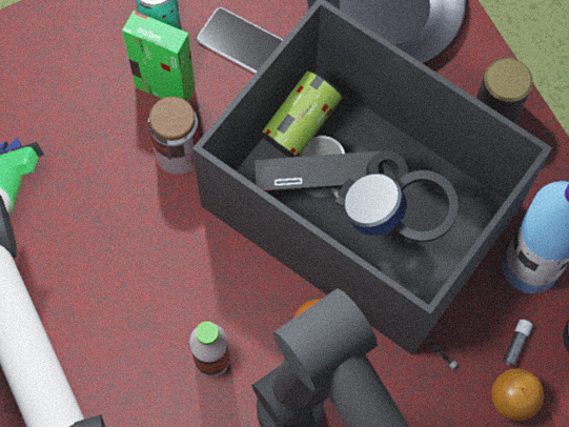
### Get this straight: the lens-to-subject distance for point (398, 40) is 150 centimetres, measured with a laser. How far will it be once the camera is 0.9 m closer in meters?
0.6 m.

